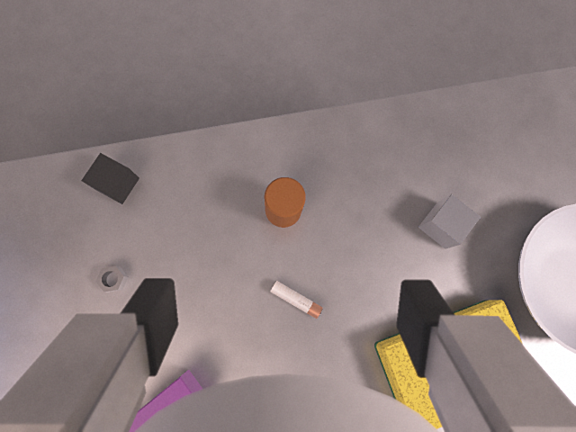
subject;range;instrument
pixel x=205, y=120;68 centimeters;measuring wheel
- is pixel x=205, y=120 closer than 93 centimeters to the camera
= yep
